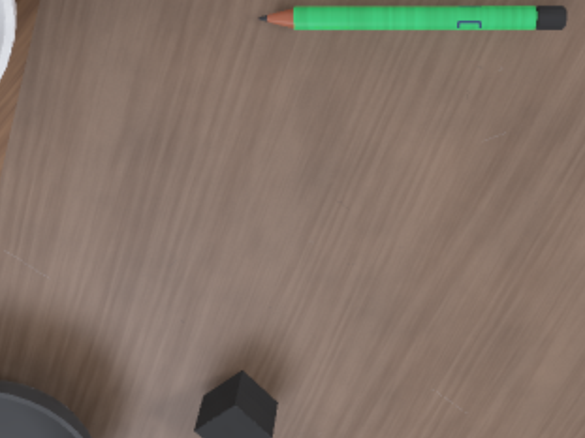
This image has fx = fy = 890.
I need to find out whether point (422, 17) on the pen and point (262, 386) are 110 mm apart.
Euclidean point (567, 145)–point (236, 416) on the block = 195 mm.
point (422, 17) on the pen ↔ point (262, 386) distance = 201 mm.
